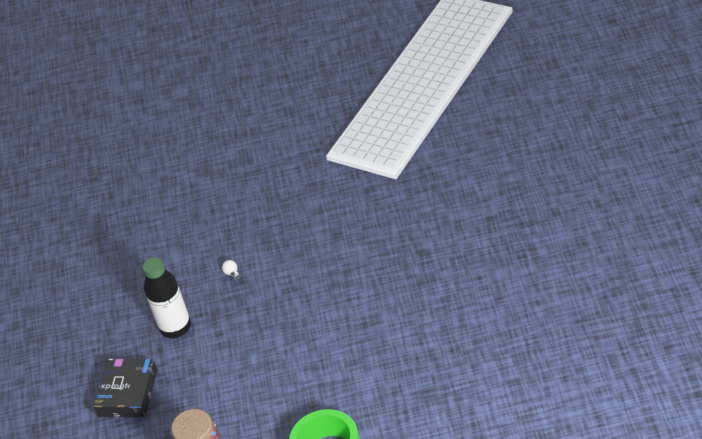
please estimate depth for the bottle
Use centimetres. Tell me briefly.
Somewhere near 260 cm.

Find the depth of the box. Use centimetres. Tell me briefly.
The box sits about 258 cm away.

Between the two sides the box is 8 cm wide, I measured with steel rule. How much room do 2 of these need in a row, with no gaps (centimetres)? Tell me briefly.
It works out to 16 cm.

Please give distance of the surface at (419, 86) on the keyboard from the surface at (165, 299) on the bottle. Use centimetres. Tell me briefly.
It comes to 62 cm.

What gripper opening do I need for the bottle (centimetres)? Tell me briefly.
5 cm wide.

